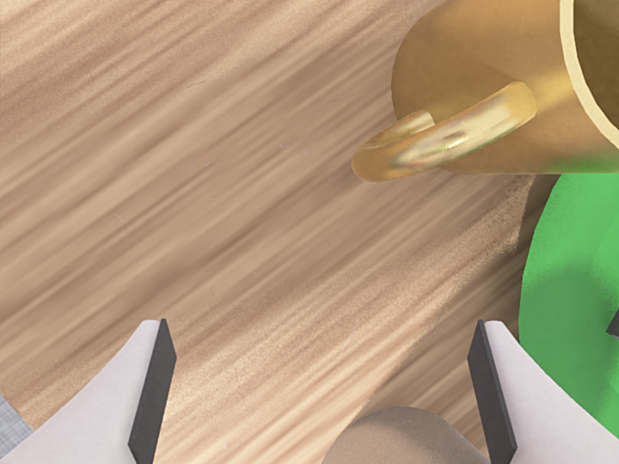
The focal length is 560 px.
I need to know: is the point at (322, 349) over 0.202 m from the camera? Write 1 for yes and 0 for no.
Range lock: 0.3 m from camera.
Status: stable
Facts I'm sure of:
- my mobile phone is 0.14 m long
1

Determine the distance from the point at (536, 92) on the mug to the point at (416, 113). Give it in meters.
0.084 m

